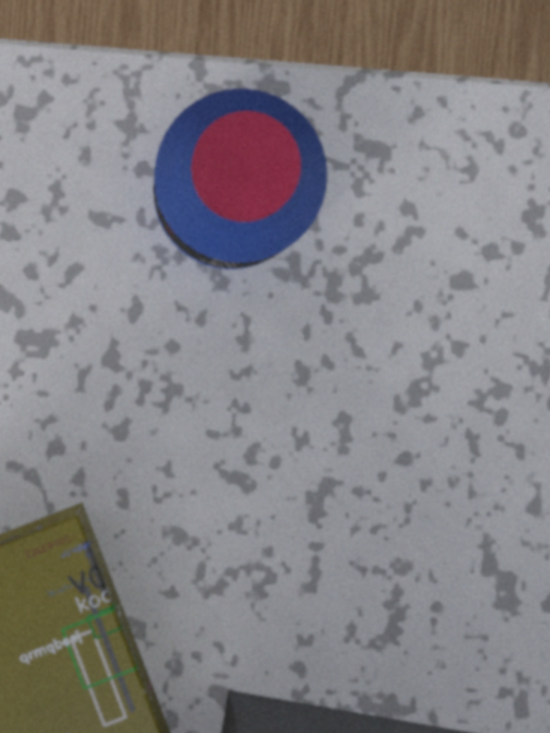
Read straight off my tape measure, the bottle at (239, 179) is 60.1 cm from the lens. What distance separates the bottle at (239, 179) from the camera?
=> 60.1 cm from the camera.
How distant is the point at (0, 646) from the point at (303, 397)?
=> It comes to 13 cm.
